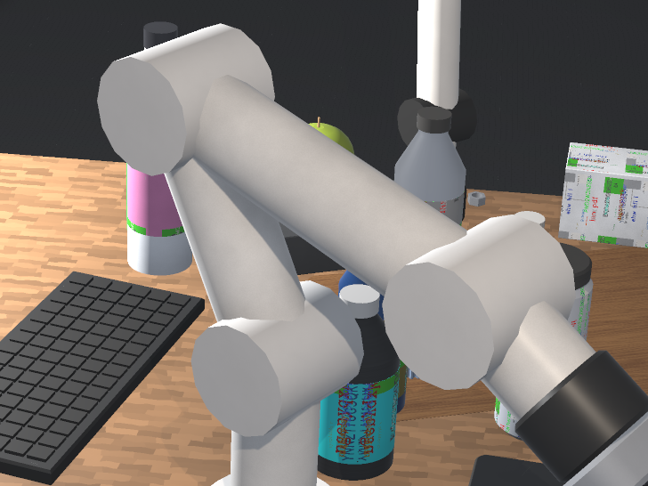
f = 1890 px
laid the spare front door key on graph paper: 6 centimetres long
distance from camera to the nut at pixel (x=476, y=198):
189.7 centimetres.
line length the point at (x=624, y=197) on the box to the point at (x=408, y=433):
41.7 centimetres.
